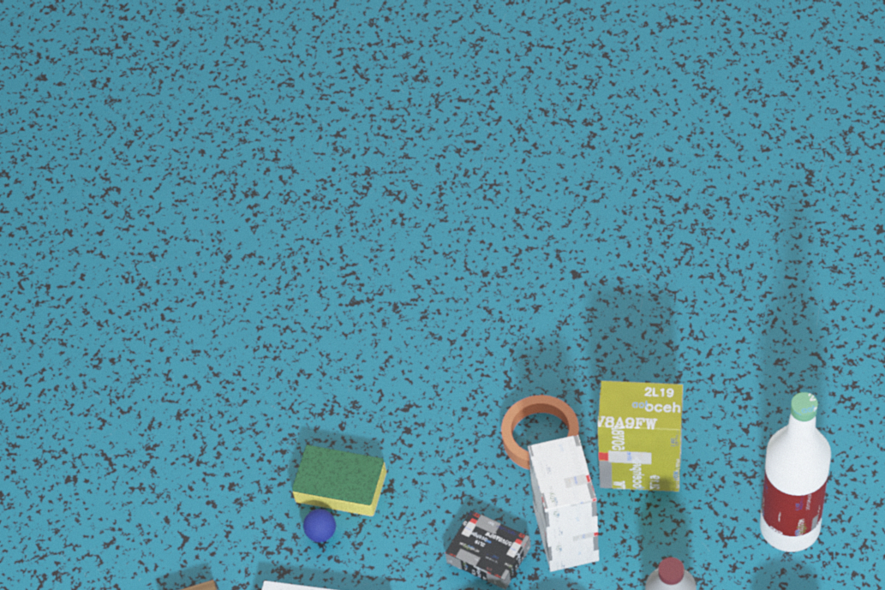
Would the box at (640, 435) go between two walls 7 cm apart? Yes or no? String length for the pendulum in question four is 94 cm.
no
